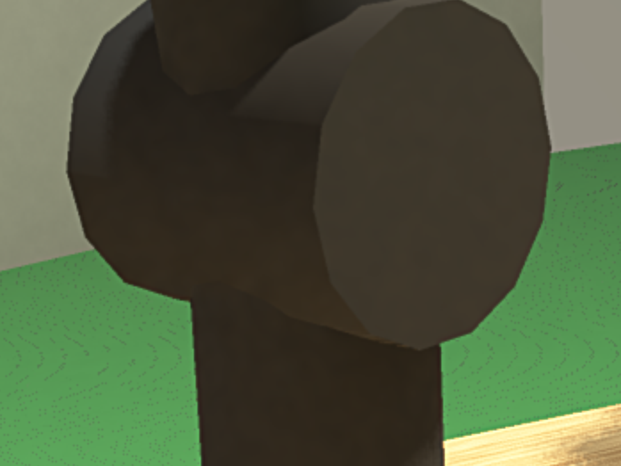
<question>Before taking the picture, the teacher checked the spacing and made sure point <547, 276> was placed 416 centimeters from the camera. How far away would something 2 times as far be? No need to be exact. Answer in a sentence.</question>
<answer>It works out to 832 centimeters.</answer>
